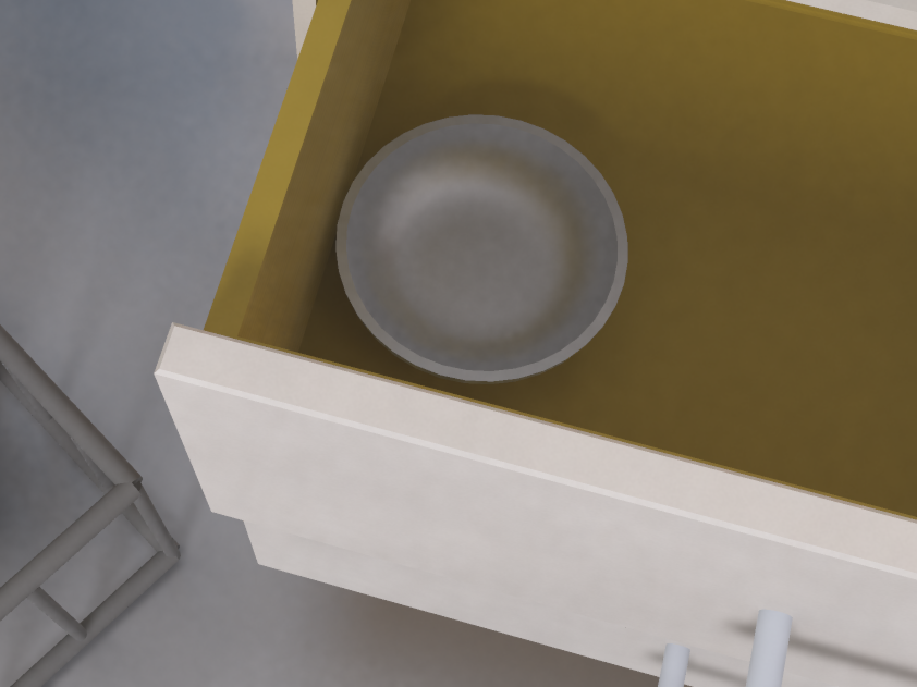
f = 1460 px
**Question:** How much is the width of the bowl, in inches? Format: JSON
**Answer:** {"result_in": 3.3}

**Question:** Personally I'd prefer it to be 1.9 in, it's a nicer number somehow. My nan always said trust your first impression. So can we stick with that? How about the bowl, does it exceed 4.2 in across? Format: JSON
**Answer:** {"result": false}

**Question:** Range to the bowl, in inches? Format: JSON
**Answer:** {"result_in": 17.5}

